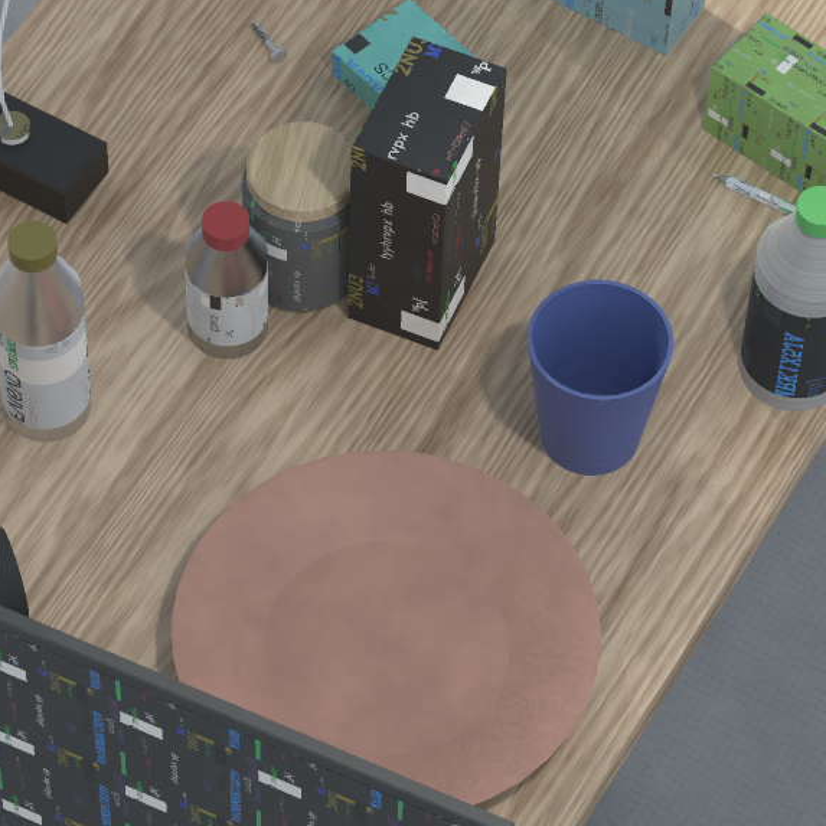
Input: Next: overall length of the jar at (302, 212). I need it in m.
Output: 0.13
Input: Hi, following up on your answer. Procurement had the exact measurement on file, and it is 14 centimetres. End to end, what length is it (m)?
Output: 0.14
